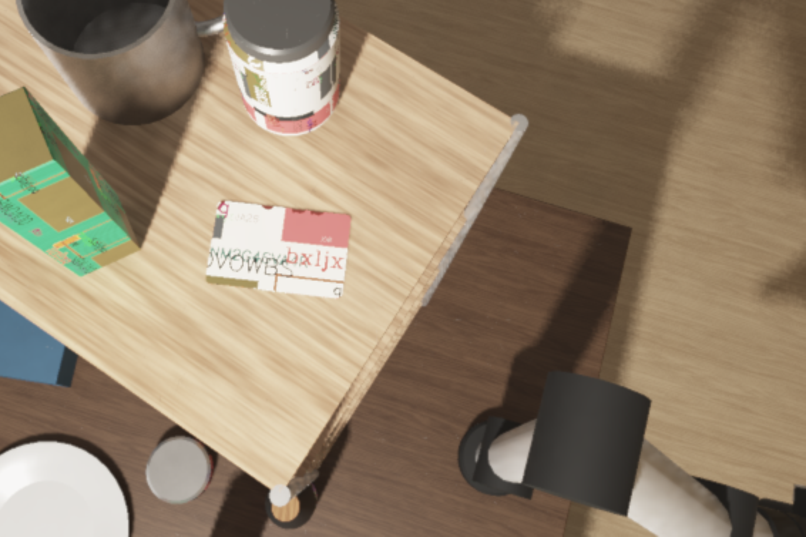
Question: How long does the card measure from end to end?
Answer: 85 mm

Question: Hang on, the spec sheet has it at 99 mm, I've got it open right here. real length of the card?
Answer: 99 mm

